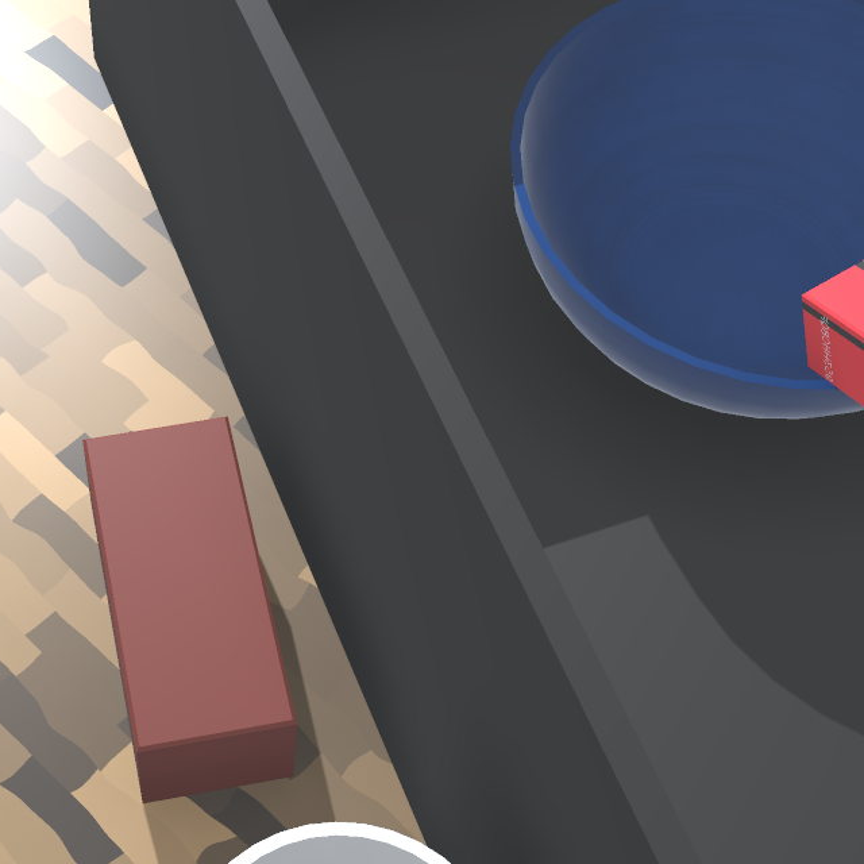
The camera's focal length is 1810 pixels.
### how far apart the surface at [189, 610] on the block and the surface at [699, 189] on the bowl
They're about 243 millimetres apart.

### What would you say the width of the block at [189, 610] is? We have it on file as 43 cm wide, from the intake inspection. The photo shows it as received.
About 43 millimetres, going by the photo. Is 43 cm a typo?

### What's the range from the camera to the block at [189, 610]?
It's about 490 millimetres away.

